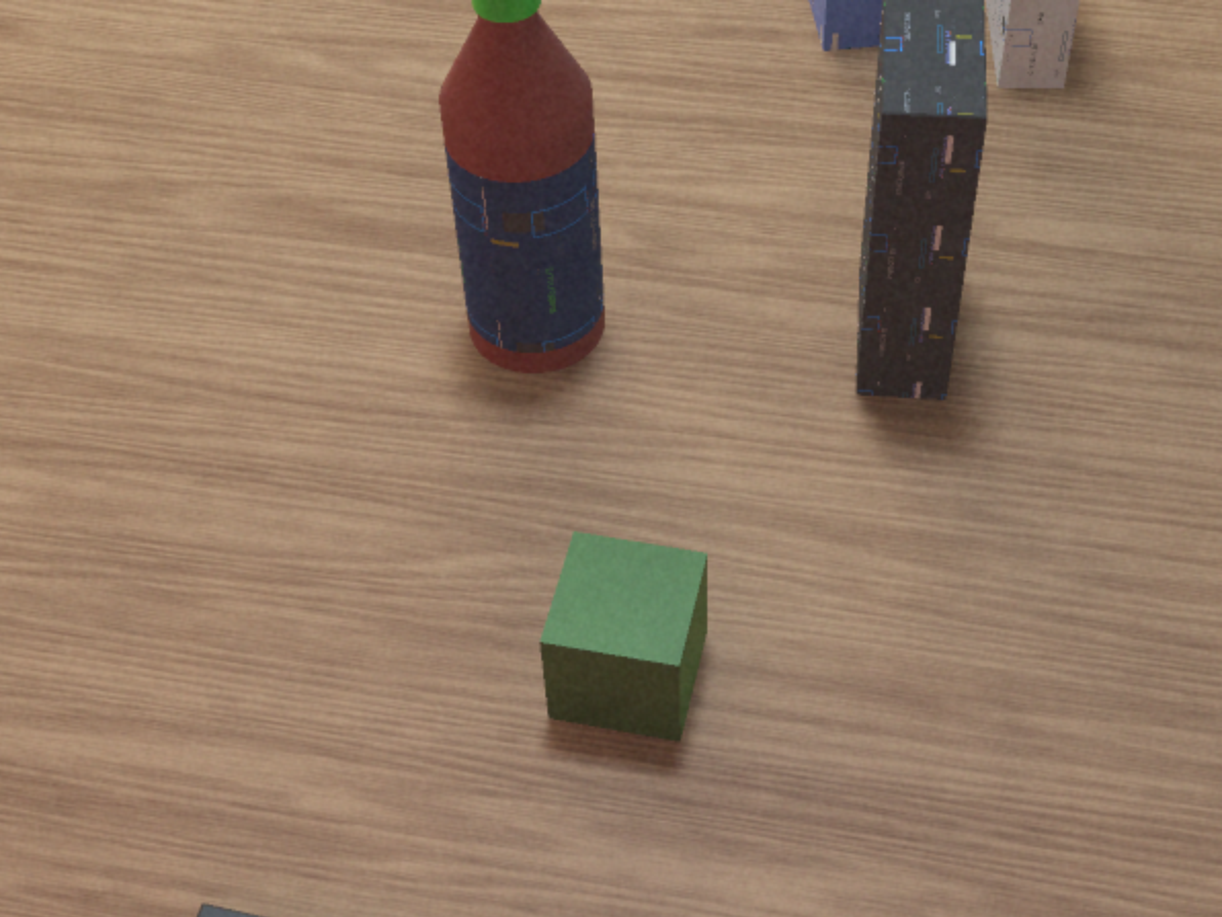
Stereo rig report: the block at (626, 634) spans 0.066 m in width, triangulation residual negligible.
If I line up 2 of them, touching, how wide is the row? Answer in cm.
13.2
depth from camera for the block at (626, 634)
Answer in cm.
79.4
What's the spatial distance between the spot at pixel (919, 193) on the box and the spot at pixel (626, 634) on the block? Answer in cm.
23.1
